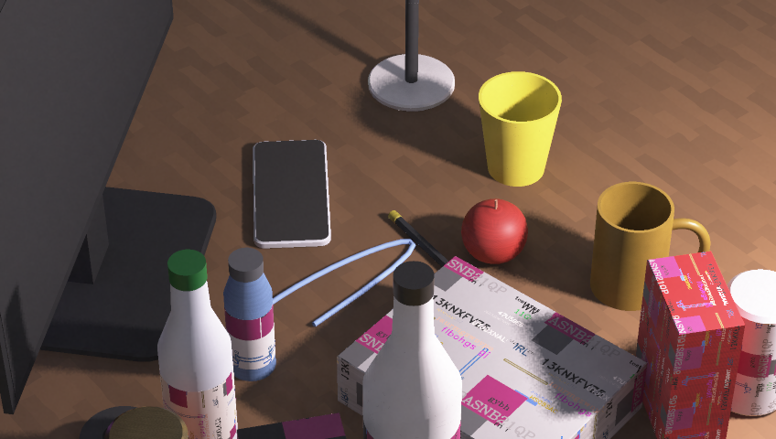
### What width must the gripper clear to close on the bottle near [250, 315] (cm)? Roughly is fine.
Looks like 4 centimeters.

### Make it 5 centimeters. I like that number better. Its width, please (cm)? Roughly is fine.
Somewhere near 4 centimeters.

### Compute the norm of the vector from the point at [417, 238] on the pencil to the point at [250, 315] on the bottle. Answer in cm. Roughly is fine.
~24 centimeters

